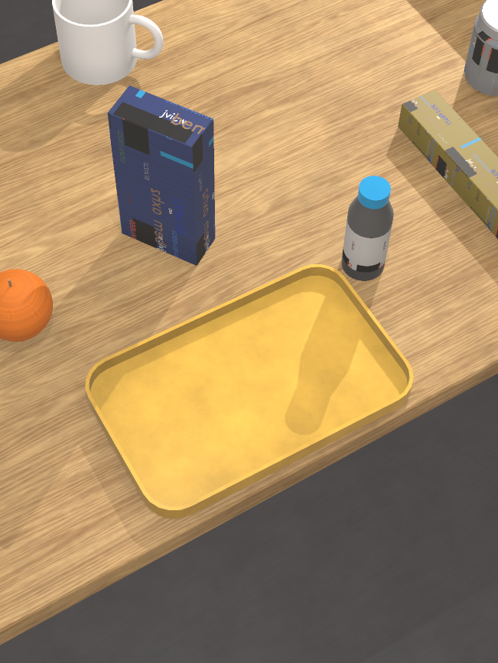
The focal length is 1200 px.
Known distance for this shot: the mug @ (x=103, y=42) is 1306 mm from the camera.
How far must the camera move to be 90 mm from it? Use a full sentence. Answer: Going by the figure you gave, it's 1216 mm.
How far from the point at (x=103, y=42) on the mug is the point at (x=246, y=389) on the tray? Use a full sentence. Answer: The Euclidean distance from the point at (x=246, y=389) on the tray to the point at (x=103, y=42) on the mug measures 435 mm.
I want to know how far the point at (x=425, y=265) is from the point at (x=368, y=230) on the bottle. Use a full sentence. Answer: The segment joining the point at (x=368, y=230) on the bottle and the point at (x=425, y=265) has a length of 110 mm.
